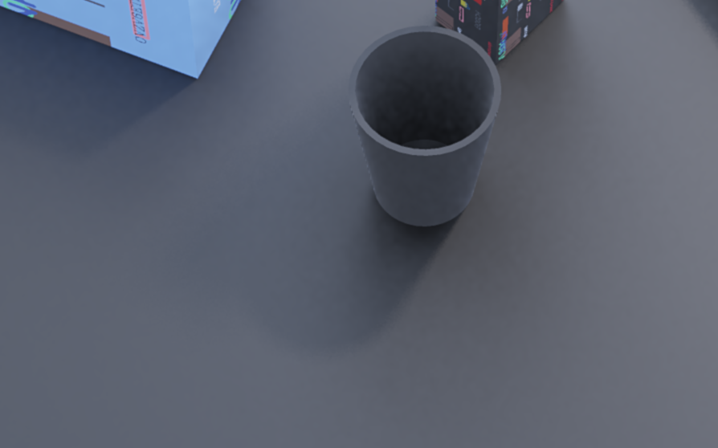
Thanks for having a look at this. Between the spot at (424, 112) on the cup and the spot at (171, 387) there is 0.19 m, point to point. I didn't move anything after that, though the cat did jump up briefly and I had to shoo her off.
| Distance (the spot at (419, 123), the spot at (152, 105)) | 0.14 m. |
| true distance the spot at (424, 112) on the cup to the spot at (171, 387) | 0.19 m. |
